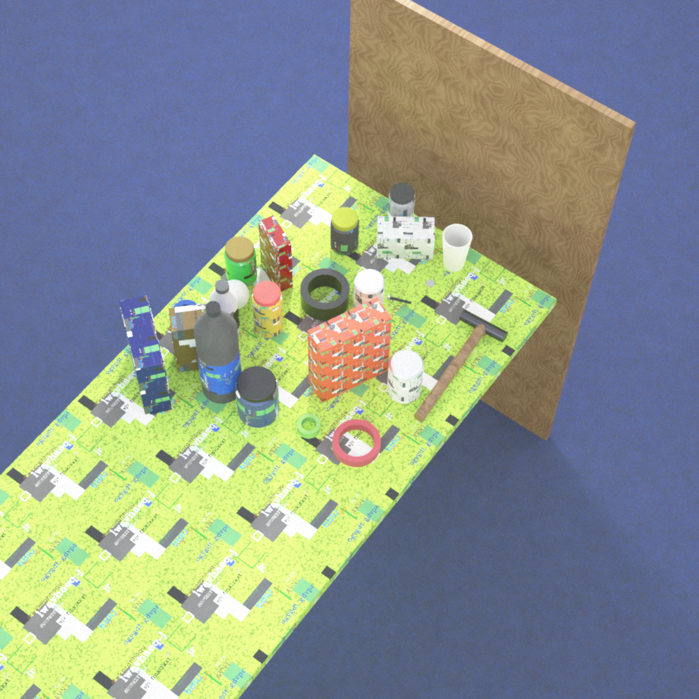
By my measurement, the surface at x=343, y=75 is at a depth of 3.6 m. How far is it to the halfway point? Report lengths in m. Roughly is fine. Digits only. 1.8
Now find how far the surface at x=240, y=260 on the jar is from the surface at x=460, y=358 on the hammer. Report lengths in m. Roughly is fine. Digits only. 0.4
